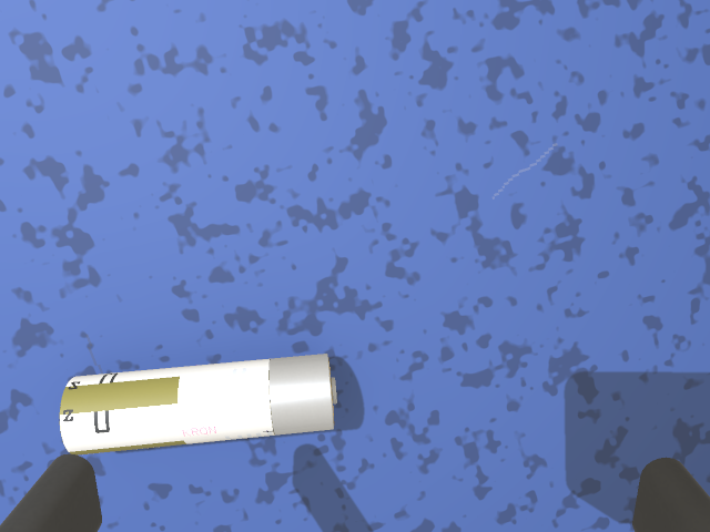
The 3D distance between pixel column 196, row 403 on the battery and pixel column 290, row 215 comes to 5.7 cm.
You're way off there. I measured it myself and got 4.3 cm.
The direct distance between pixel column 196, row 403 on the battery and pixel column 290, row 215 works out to 4.3 cm.
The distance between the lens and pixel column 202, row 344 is 12.5 cm.
